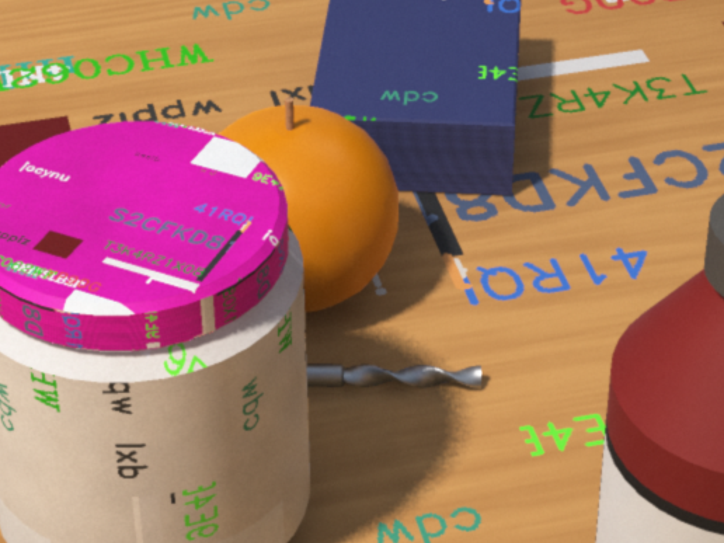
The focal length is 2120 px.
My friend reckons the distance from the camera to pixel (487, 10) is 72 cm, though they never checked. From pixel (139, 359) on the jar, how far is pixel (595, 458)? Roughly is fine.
16 cm

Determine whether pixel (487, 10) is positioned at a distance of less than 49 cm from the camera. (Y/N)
N

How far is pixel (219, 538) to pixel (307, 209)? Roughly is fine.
11 cm

